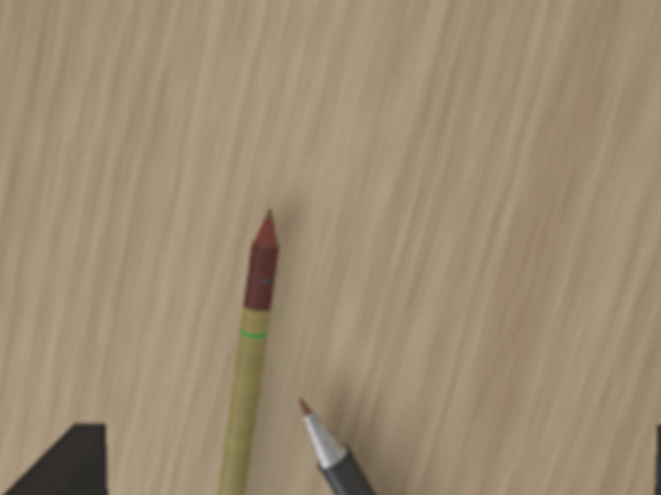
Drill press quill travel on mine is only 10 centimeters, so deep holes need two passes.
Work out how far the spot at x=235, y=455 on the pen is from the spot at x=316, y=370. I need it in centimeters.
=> A straight line from the spot at x=235, y=455 on the pen to the spot at x=316, y=370 would be 3.2 centimeters long.
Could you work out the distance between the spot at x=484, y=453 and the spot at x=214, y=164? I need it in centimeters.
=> The 3D distance between the spot at x=484, y=453 and the spot at x=214, y=164 comes to 10.7 centimeters.
